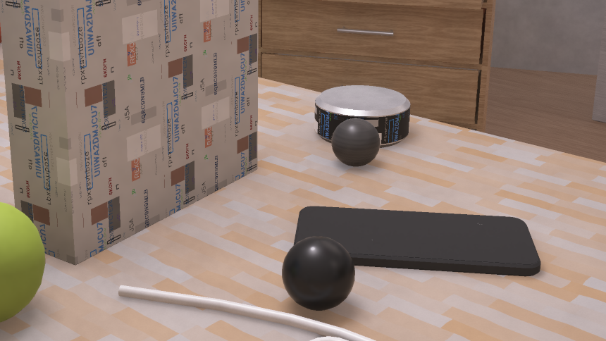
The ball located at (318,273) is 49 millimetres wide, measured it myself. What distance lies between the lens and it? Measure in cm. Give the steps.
Physical size = 4.9 cm (as stated)
Endpoints: (292, 247), (344, 299)
Size in pixels = √((344 − 292)² + (299 − 247)²) = 74 px
Focal length ≈ 920 px
Distance from the camera = focal length × physical size / size in pixels = 920 × 4.9 / 74 = 60.9 cm
